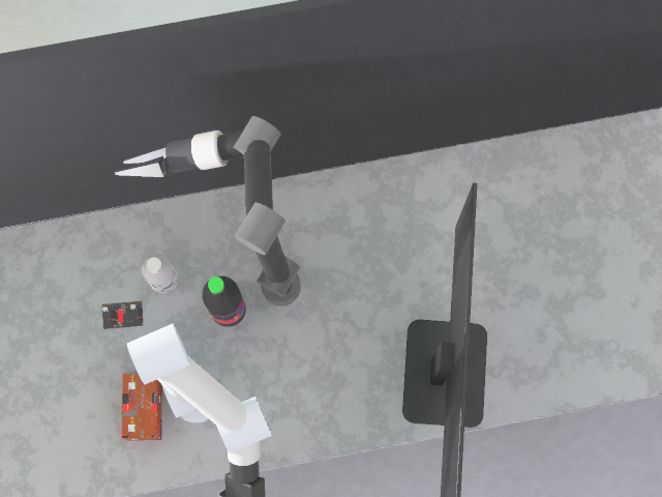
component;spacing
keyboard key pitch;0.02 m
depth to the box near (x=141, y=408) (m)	2.72
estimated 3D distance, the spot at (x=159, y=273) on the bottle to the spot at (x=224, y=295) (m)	0.18
